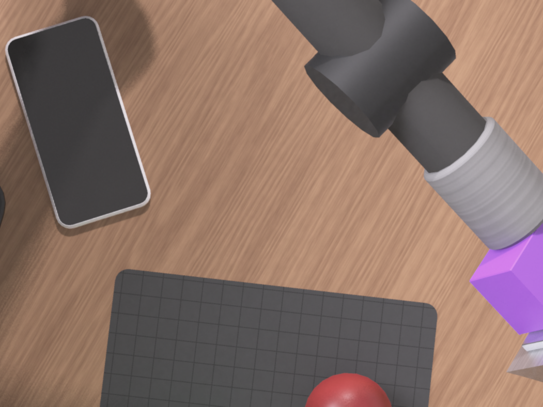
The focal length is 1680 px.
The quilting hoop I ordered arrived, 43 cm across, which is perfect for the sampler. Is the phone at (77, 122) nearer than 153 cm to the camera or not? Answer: yes
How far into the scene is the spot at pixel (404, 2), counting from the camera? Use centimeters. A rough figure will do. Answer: 97
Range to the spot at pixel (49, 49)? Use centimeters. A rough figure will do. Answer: 128
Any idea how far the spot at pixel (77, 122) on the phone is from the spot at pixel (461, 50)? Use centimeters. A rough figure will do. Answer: 30
